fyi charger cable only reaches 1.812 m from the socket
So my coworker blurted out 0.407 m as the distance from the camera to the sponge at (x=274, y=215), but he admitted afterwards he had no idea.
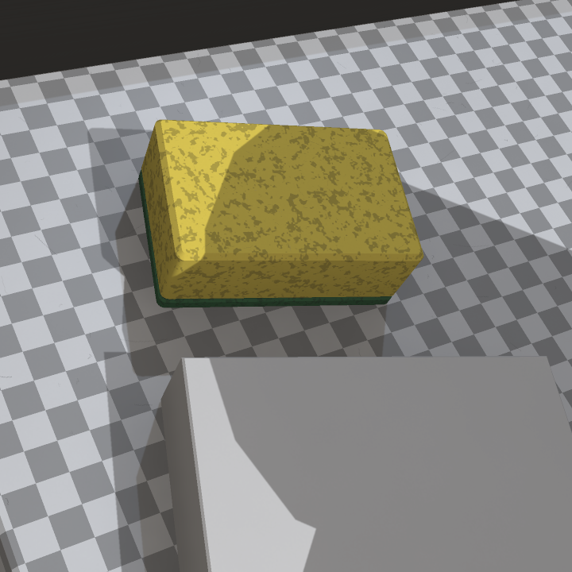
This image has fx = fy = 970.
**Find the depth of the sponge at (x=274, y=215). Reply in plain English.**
Maybe 0.368 m.

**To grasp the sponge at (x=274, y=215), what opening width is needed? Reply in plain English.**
0.073 m

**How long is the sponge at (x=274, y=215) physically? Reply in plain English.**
Around 0.106 m, longest side.

